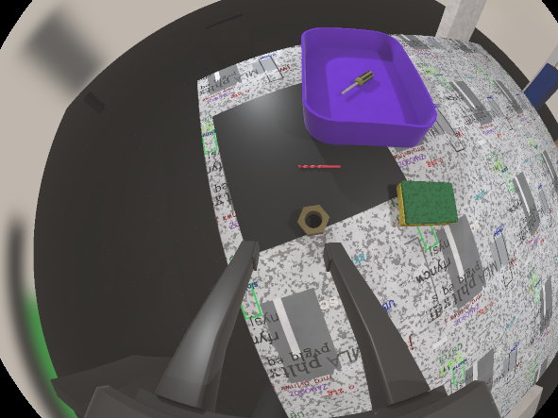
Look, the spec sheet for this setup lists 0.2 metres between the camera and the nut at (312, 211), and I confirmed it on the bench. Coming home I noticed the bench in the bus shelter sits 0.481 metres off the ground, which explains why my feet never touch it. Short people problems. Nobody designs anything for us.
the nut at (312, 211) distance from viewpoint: 0.2 metres
